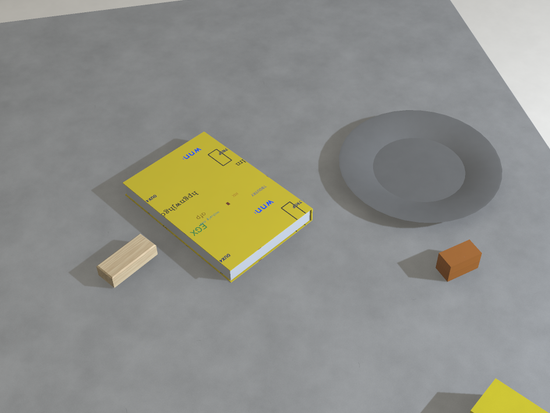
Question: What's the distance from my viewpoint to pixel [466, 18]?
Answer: ~248.8 cm

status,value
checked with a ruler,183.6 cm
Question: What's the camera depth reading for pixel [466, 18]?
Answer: 183.6 cm

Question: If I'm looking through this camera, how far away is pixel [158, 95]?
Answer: ~84.8 cm

